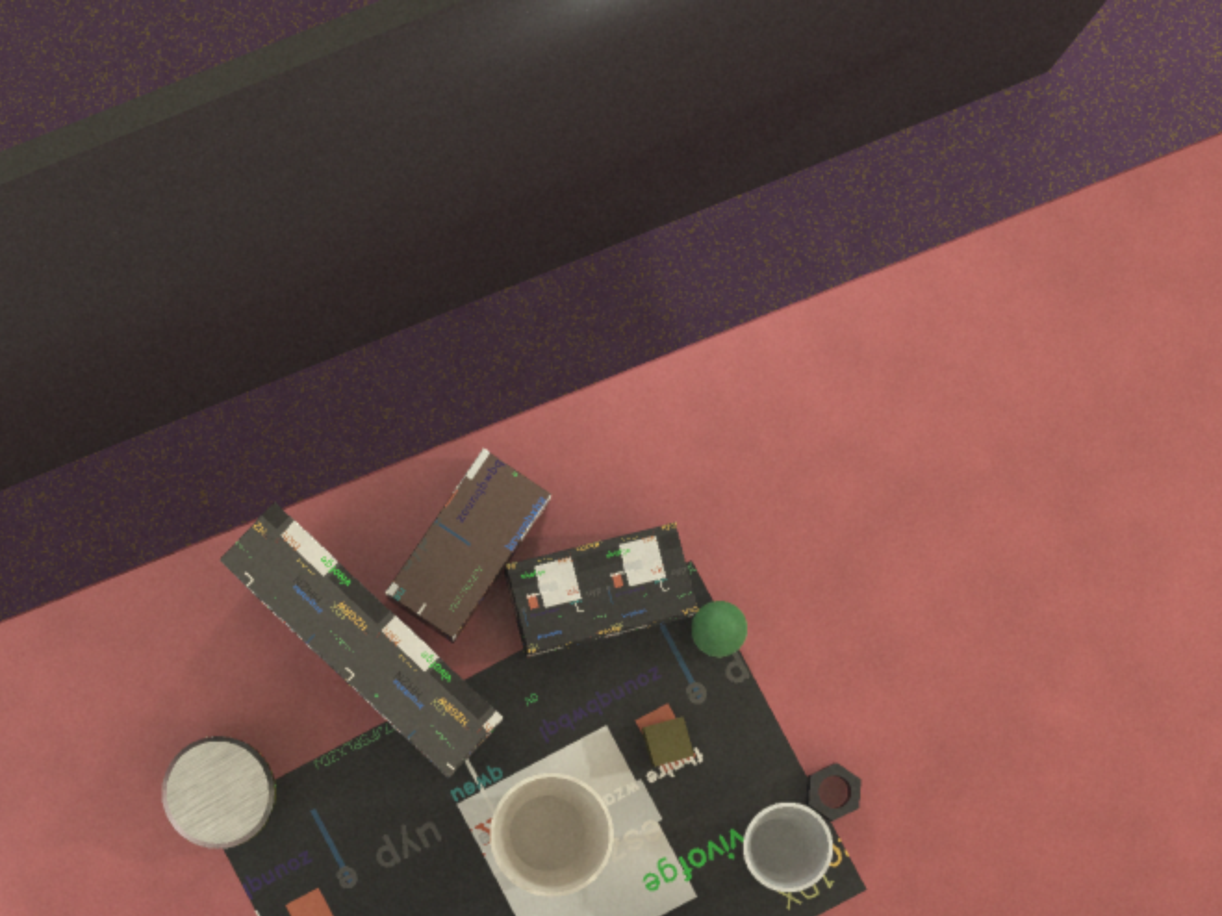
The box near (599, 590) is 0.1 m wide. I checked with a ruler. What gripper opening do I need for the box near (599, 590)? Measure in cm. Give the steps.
True size = 10.0 cm, as given
Answer: 10.0 cm
